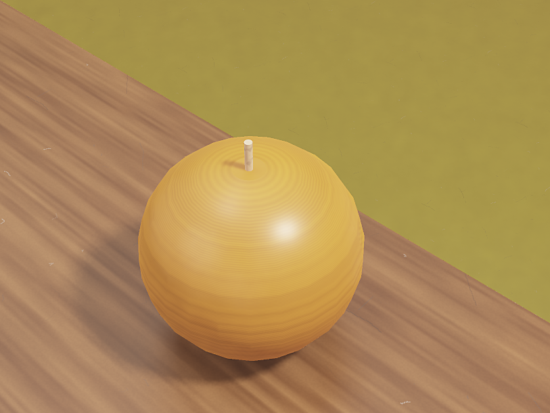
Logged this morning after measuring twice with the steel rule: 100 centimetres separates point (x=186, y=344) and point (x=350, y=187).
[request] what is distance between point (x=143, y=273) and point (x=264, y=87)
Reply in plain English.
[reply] 120.8 centimetres
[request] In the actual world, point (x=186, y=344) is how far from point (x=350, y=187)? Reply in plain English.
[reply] 100 centimetres, as you mentioned.
